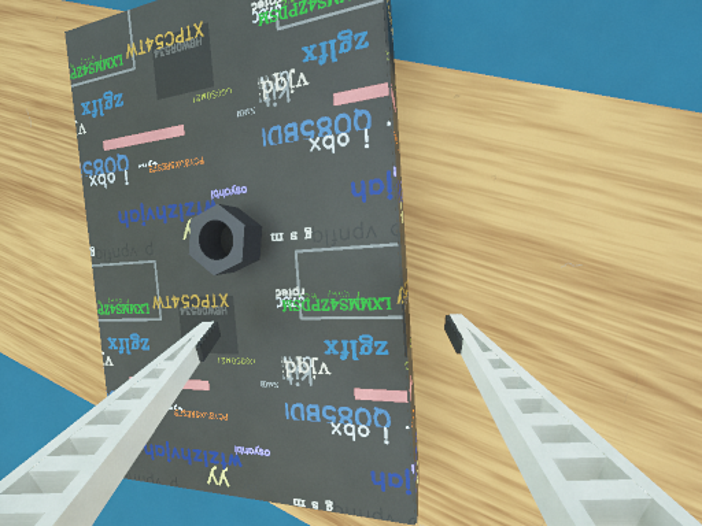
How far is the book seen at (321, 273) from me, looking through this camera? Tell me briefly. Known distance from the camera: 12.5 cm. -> Based on your figure, 12.5 cm.
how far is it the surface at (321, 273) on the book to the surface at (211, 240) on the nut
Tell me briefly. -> Straight line: 5.2 cm.
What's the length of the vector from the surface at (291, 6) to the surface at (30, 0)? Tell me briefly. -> 21.5 cm
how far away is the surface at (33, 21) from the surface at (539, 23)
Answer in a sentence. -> It comes to 30.8 cm.
